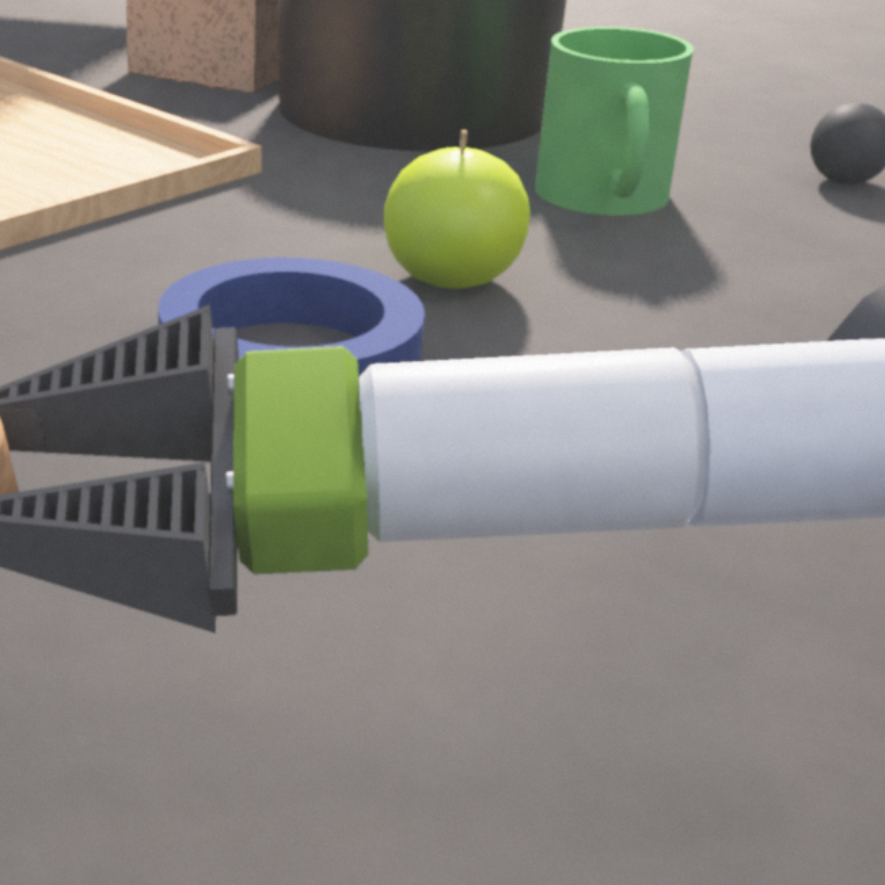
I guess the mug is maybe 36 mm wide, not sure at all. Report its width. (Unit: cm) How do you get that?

Distance from the camera: about 78.4 cm
Edges: (543, 113), (679, 128)
Apparent span = sqrt((679 - 543)^2 + (128 - 113)^2) = 137 px
Focal length: about 1550 px
True span = distance from the camera * apparent span / focal length = 78.4 * 137 / 1550 = 6.9 cm
